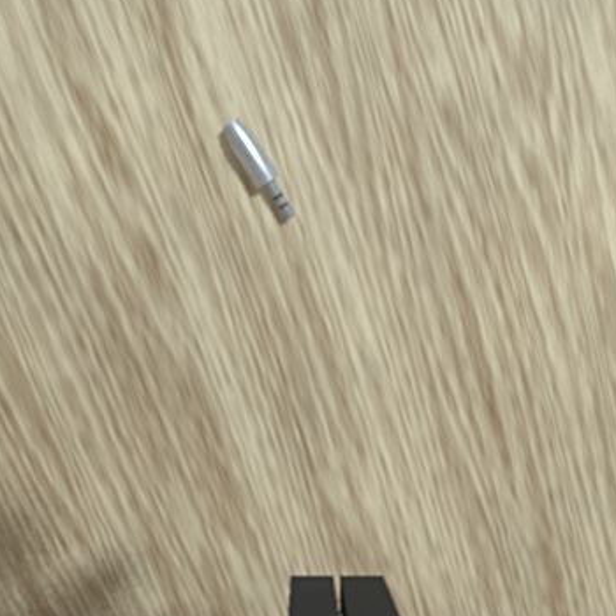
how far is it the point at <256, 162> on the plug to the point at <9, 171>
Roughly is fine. 8 cm
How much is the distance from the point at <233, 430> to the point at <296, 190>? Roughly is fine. 9 cm
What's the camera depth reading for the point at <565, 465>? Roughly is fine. 26 cm
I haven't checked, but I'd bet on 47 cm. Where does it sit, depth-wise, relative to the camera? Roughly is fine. 26 cm
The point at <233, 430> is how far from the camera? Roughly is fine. 25 cm
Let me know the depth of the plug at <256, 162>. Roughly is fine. 21 cm
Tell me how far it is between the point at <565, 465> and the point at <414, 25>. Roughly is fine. 17 cm
